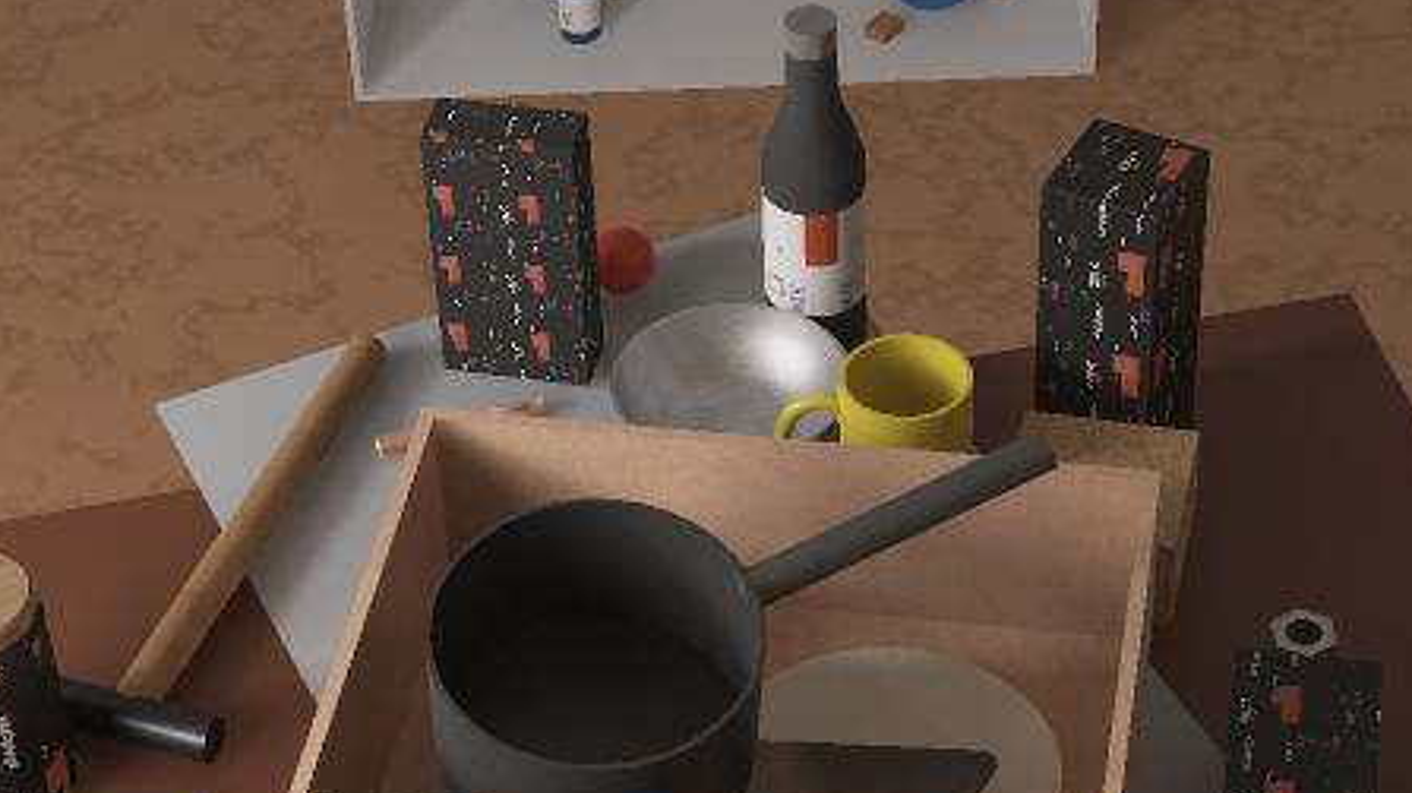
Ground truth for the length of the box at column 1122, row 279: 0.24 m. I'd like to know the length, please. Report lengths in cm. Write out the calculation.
Real size ≈ 24.0 cm, as given
Answer: 24.0 cm
